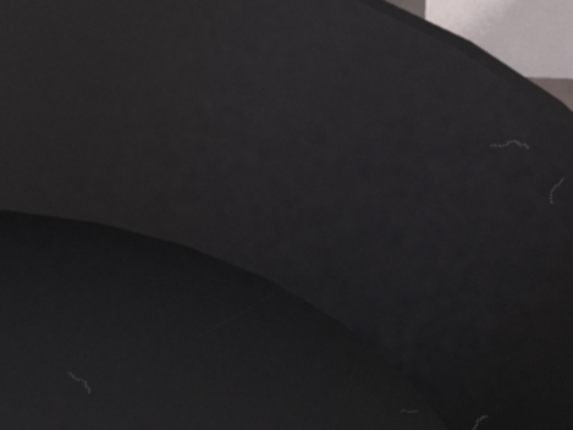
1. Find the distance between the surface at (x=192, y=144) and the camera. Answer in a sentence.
The depth is 37.2 centimeters.
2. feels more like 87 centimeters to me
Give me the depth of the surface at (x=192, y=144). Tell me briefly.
Maybe 37.2 centimeters.
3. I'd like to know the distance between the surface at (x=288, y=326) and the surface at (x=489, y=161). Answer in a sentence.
It's about 4.3 centimeters.
